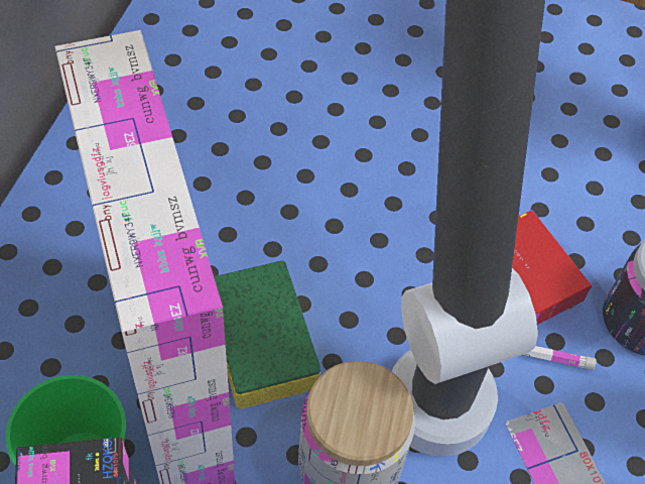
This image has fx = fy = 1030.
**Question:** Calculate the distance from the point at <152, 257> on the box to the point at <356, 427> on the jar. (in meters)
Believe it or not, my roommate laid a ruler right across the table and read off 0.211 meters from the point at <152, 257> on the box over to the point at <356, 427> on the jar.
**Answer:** 0.211 meters

